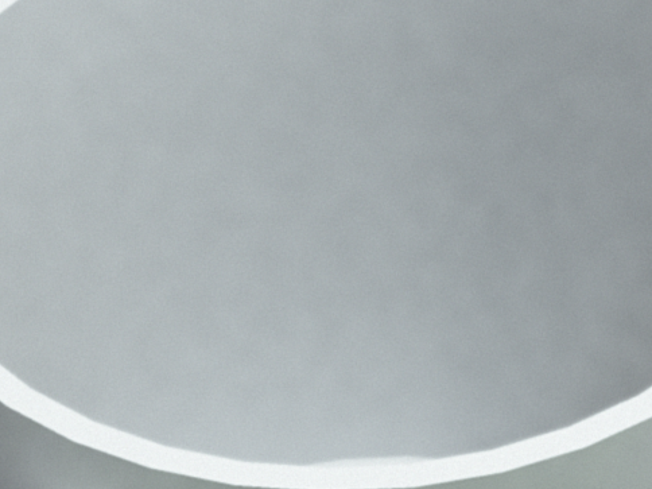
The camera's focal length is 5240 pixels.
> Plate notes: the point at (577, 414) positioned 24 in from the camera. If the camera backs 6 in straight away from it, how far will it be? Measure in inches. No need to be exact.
30 in.
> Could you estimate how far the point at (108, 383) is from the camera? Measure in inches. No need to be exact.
24 in.
